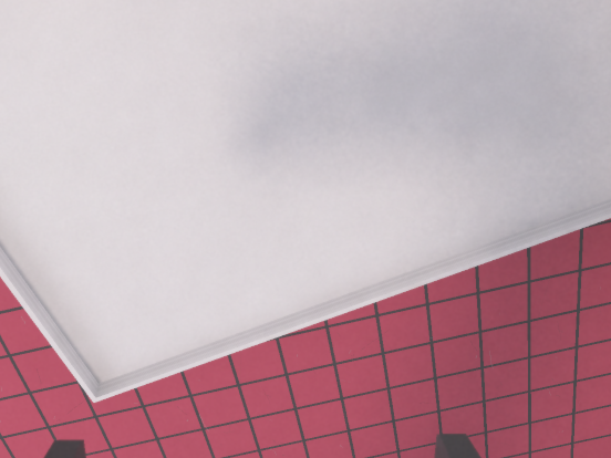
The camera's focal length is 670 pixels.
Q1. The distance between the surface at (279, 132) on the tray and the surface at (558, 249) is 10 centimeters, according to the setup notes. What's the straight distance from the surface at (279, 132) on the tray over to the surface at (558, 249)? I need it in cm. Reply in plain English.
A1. Straight-line distance, the surface at (279, 132) on the tray to the surface at (558, 249): 10 cm.

